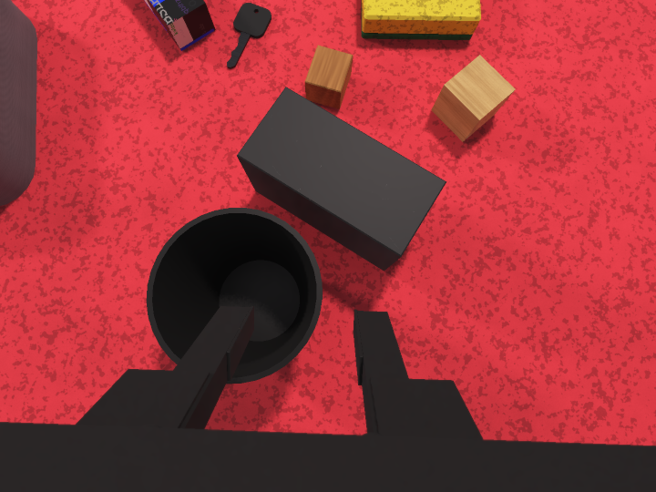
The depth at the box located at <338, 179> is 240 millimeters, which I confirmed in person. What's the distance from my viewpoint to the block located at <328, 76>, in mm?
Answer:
299 millimeters
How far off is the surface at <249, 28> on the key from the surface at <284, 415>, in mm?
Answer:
295 millimeters
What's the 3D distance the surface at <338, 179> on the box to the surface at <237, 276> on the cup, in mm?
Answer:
108 millimeters
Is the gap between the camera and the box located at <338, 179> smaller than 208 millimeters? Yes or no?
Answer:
no
